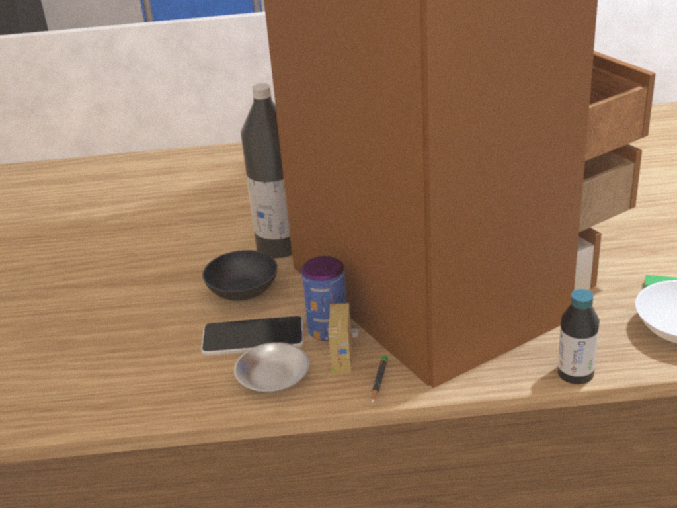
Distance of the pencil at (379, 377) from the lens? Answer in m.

roughly 1.38 metres

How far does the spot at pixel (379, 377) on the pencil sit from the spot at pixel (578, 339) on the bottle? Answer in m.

roughly 0.29 metres

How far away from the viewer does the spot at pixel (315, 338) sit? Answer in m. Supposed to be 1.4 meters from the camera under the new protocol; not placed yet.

roughly 1.47 metres

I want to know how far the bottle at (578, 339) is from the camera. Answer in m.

roughly 1.31 metres

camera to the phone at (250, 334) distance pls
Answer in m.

roughly 1.49 metres

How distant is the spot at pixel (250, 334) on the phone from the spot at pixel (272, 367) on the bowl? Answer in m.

roughly 0.09 metres

